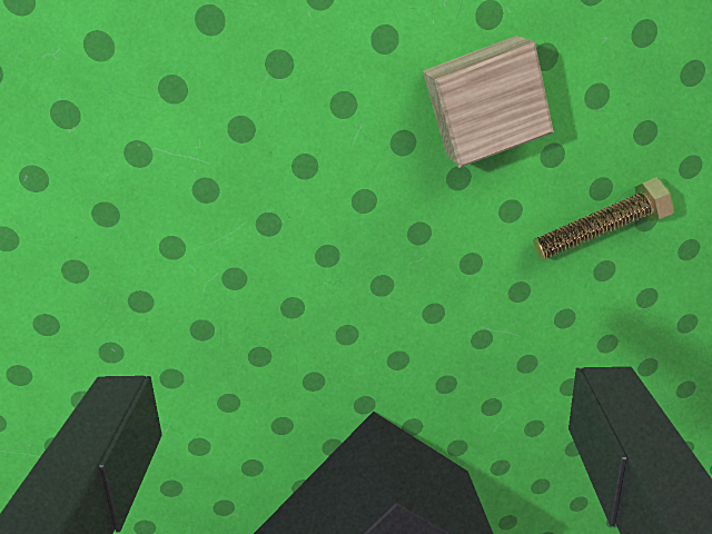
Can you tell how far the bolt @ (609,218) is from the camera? Approx. 12.4 inches
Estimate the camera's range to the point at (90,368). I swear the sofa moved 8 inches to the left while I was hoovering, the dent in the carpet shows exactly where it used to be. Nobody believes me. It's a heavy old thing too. Approx. 12.9 inches
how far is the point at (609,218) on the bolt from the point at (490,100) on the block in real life Approx. 3.5 inches
